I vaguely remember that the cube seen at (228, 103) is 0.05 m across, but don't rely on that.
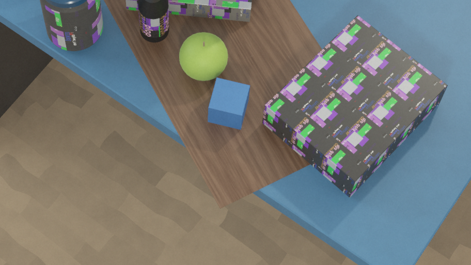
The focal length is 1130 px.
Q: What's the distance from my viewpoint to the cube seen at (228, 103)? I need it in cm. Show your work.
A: Real size ~ 5.0 cm
Edges: (210, 99), (246, 107)
Apparent size = sqrt((246 - 210)**2 + (107 - 99)**2) = 37 px
Distance from the camera = focal length * real size / apparent size = 1130 * 5.0 / 37 = 152.7 cm
